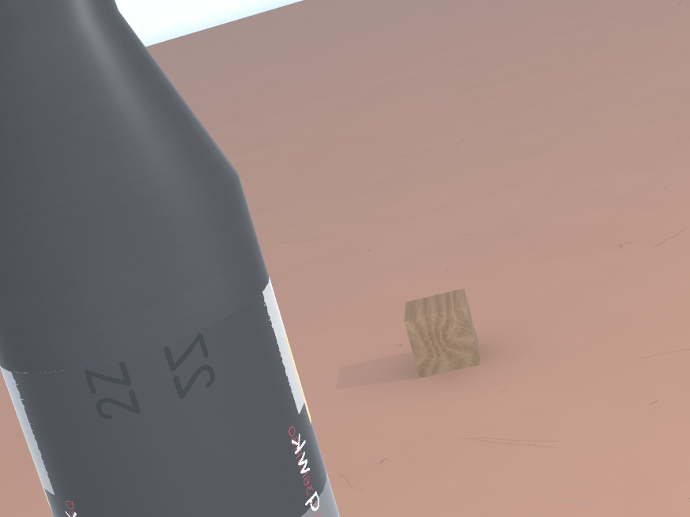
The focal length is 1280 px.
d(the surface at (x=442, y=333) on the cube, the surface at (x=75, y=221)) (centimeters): 29.3
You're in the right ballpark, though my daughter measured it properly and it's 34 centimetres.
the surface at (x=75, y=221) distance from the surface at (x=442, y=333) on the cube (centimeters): 34
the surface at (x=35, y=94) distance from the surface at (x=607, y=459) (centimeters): 27.8
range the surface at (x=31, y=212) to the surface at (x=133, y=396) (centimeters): 4.7
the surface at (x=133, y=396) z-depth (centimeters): 28.6
